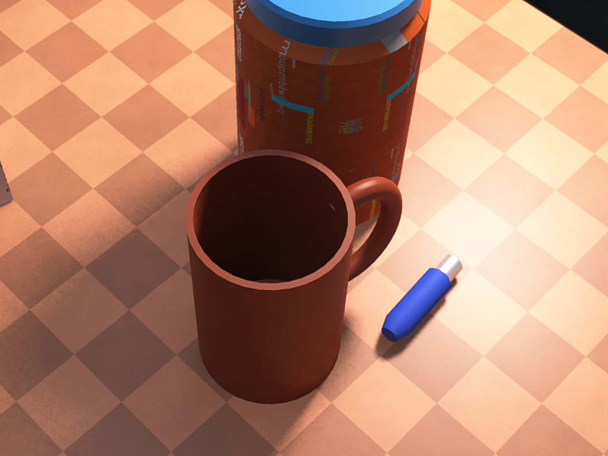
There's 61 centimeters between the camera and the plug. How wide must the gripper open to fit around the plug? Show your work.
Depth = 61.0 cm, as given
Opposite edges: (411, 288), (433, 307)
Size in the image = √((433 - 411)² + (307 - 288)²) = 29 px
Focal length ≈ 1070 px
Real size = depth · size in the image / focal length = 61.0 · 29 / 1070 = 1.7 cm
